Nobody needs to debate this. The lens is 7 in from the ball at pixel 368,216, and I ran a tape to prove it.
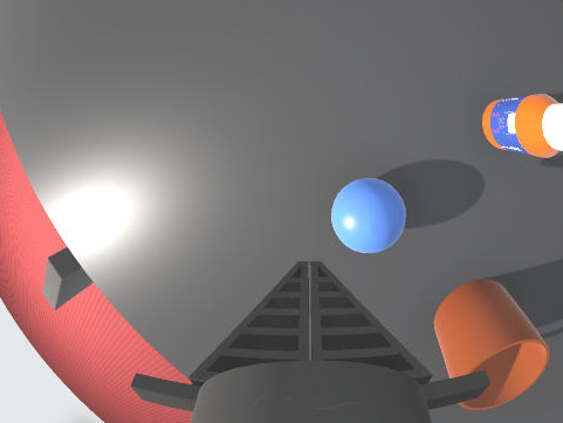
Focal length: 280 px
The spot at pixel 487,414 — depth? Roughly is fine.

The depth is 11 in.

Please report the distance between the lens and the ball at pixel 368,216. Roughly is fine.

You said it's 7 in.

